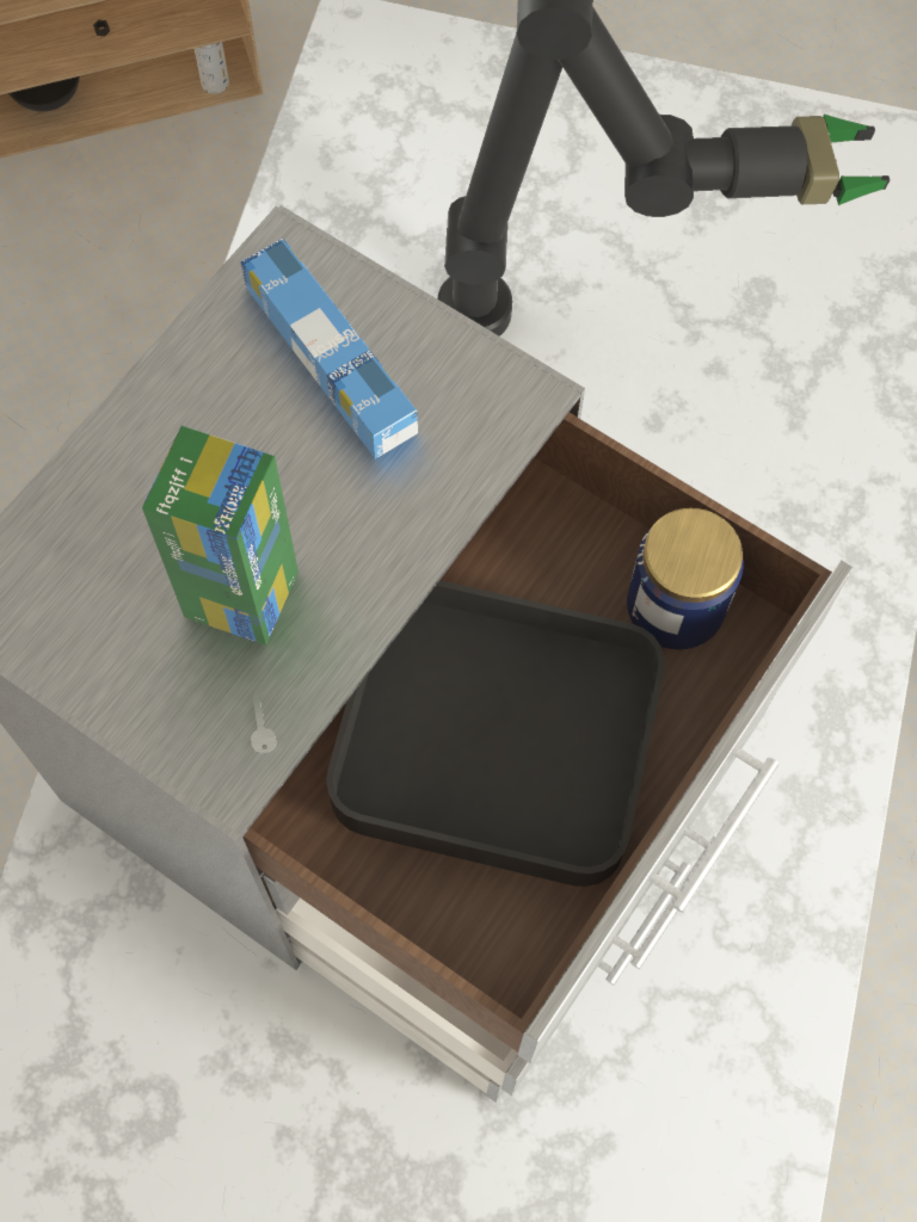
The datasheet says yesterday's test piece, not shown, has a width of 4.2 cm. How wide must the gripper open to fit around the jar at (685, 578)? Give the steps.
Depth ≈ 136.6 cm
Edge pixels: (637, 559), (732, 598)
Apparent size = √((732 - 637)² + (598 - 559)²) = 103 px
Focal length ≈ 1670 px
Actual size = depth · apparent size / focal length = 136.6 · 103 / 1670 = 8.4 cm
